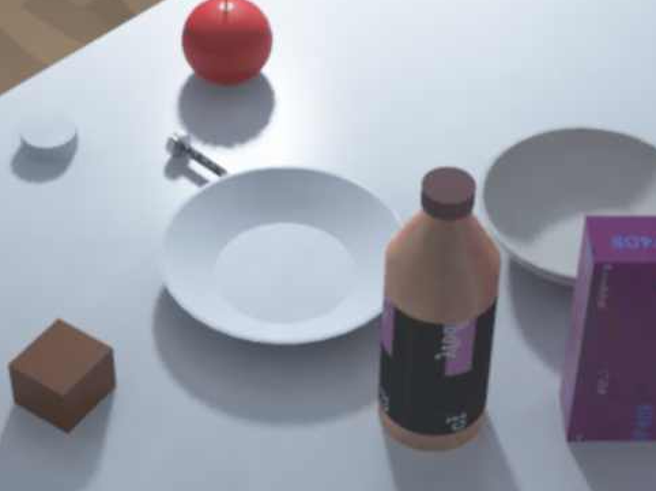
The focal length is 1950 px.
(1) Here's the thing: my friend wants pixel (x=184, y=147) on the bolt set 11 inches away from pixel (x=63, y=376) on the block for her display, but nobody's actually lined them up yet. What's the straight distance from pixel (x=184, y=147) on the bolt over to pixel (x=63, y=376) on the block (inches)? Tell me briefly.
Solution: Straight line: 9.5 inches.
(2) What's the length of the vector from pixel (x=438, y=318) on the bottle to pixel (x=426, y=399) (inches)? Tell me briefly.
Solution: I get 2.7 inches.
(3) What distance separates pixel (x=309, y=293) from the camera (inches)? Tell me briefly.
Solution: Its depth is about 49.8 inches.
